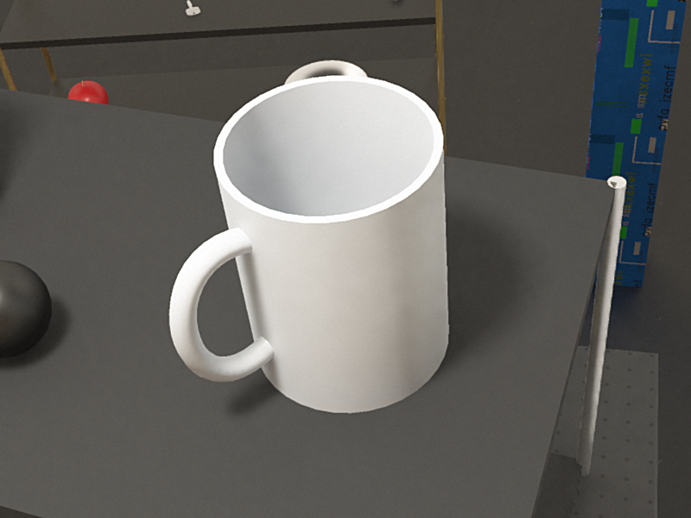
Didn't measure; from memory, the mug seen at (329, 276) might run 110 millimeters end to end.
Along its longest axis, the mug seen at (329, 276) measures 134 millimeters.
